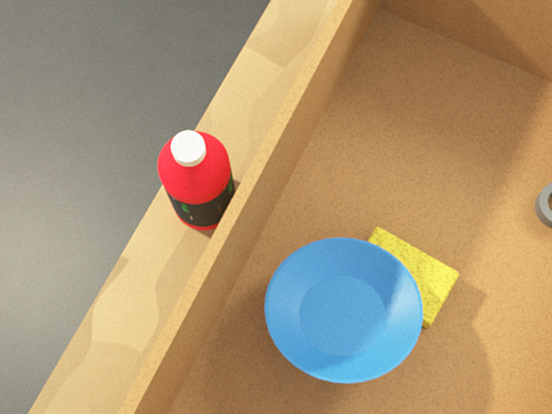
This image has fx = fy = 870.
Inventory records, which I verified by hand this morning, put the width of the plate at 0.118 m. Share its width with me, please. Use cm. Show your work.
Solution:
Actual size = 11.8 cm (as stated)
Answer: 11.8 cm
